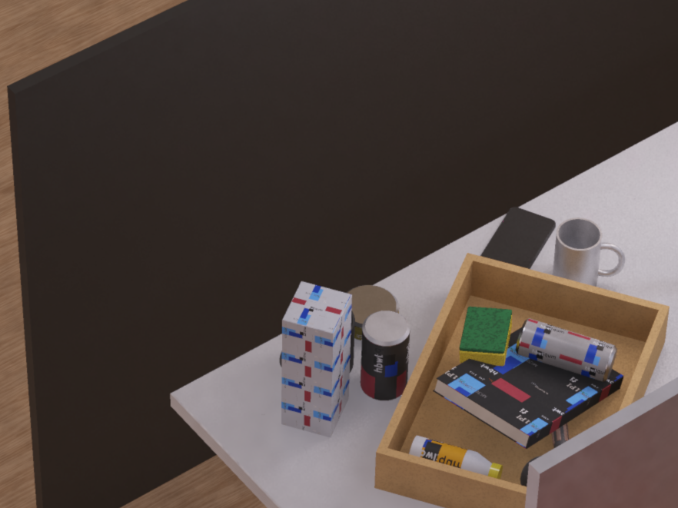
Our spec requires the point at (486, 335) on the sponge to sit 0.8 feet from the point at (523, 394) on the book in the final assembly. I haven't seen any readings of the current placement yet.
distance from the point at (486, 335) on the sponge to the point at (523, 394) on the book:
0.4 feet.
